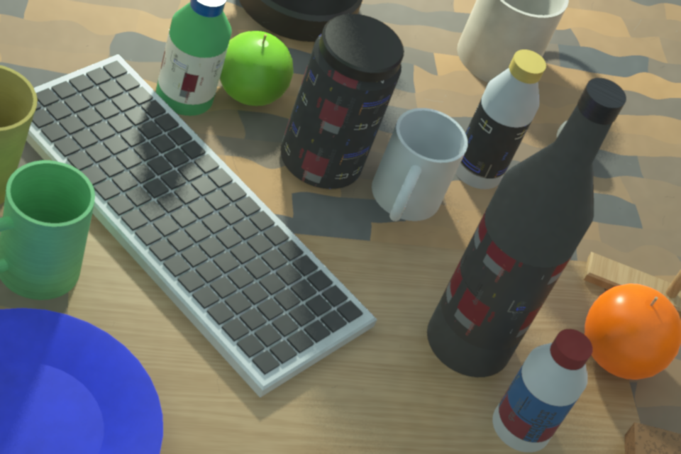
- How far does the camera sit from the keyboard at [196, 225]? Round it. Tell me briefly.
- Approximately 47 inches.
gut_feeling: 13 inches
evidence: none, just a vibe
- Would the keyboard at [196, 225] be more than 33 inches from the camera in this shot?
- Yes
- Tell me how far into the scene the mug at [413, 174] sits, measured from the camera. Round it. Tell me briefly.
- Looks like 49 inches.
